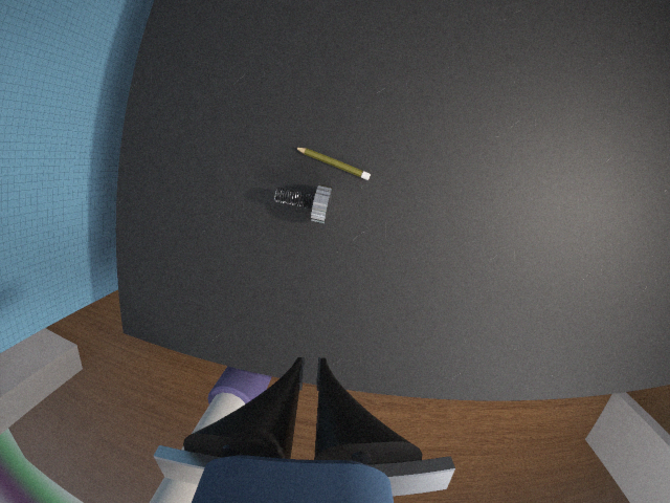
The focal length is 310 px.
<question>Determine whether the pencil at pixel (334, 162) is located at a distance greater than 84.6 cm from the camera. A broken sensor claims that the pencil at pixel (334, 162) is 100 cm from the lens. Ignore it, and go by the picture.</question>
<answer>nope</answer>
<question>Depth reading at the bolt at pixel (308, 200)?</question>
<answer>38.1 cm</answer>
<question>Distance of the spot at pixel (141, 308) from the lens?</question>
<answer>47 cm</answer>
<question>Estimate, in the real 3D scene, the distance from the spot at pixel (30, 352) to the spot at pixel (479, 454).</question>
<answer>298.6 cm</answer>
